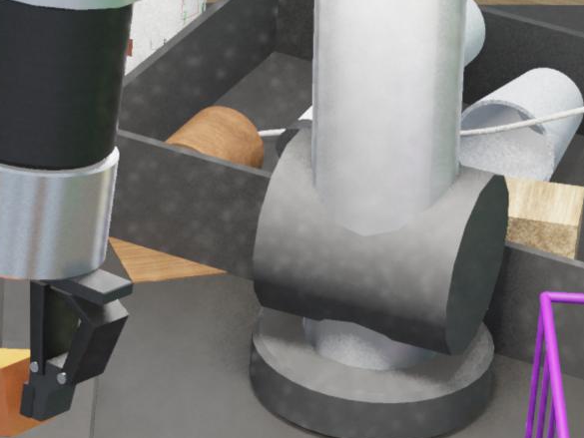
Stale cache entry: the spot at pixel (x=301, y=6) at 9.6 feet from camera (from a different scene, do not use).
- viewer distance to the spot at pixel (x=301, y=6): 8.3 feet.
